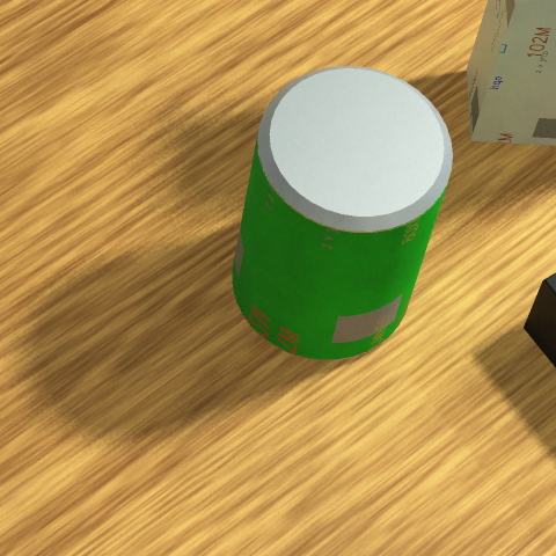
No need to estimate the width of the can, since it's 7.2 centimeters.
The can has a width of 7.2 centimeters.
